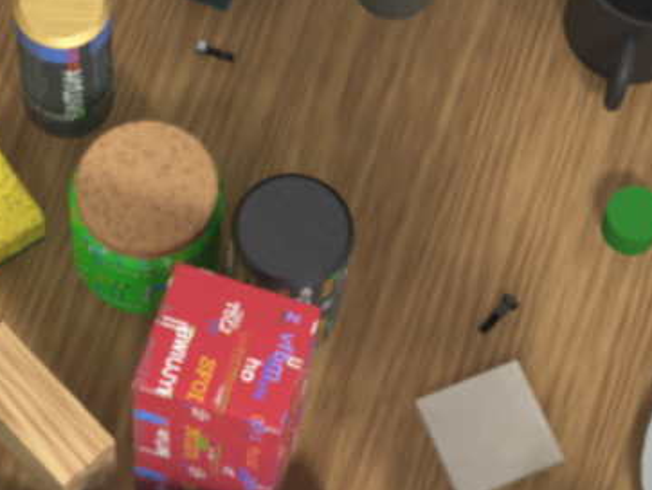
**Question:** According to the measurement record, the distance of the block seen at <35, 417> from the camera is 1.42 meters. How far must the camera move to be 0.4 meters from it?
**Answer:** Going by the figure you gave, it's 1.02 meters.

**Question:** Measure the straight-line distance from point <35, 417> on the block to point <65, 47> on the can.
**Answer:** It comes to 0.2 meters.

